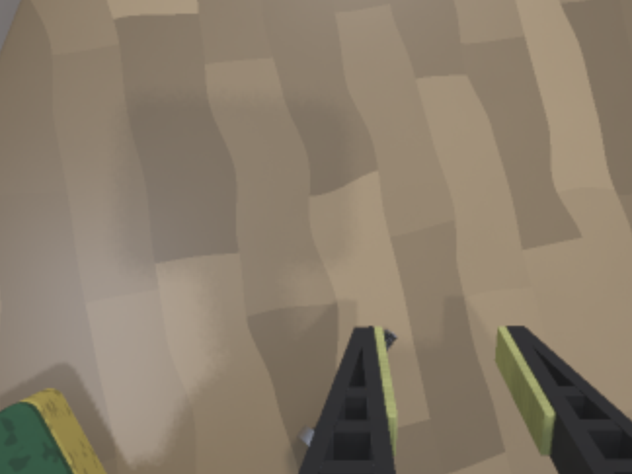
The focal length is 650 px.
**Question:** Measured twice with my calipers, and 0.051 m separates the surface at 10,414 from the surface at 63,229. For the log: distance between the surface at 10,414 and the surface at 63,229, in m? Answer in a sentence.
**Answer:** The vector from the surface at 10,414 to the surface at 63,229 has a length of 0.051 m.

